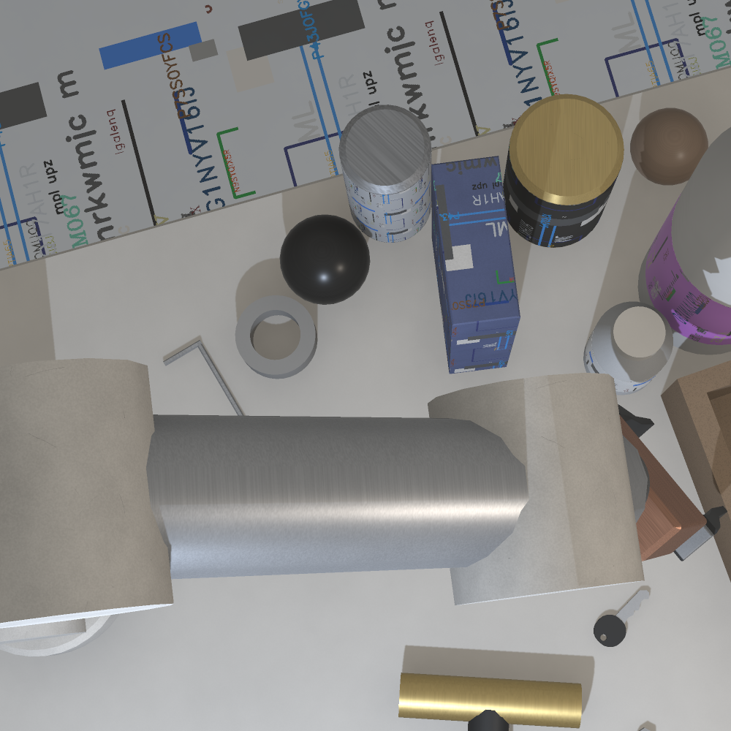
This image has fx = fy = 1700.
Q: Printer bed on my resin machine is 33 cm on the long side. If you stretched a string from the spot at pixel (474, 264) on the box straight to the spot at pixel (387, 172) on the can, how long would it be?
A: 9.2 cm
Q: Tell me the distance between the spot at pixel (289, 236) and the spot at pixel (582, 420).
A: 37.2 cm
